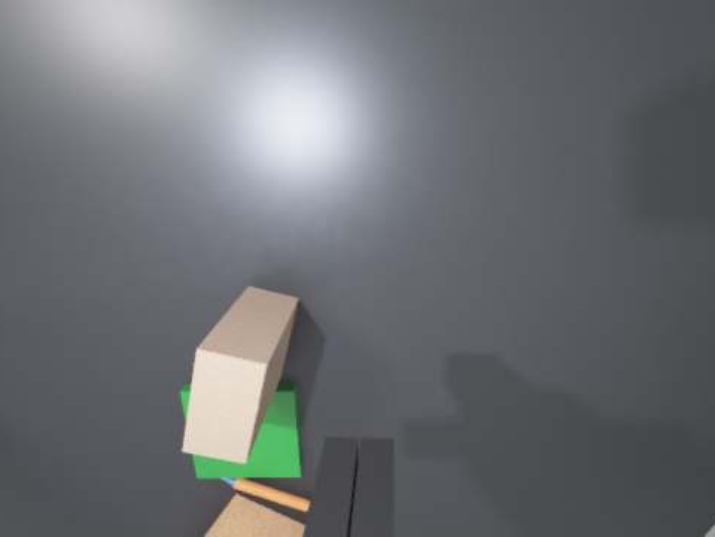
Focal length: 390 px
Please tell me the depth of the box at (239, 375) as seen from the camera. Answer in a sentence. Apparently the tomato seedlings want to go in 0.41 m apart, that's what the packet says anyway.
Along the camera's viewing axis, the box at (239, 375) is 0.23 m out.
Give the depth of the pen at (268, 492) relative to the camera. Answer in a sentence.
Along the camera's viewing axis, the pen at (268, 492) is 0.378 m out.
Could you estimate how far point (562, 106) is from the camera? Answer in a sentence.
The scene depth at point (562, 106) is 0.259 m.
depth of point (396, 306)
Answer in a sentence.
Point (396, 306) has a depth from the camera of 0.316 m.
